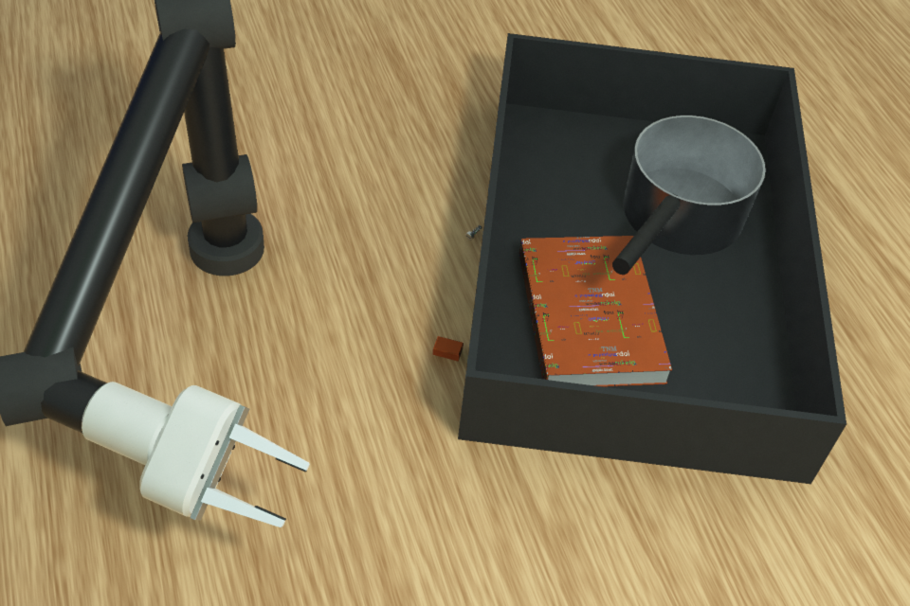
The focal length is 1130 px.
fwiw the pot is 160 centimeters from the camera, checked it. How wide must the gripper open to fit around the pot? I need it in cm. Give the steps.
Distance from the camera = 160.0 cm, as given
Edge pixels: (625, 187), (748, 214)
Apparent span = sqrt((748 - 625)^2 + (214 - 187)^2) = 126 px
True span = distance from the camera * apparent span / focal length = 160.0 * 126 / 1130 = 17.8 cm
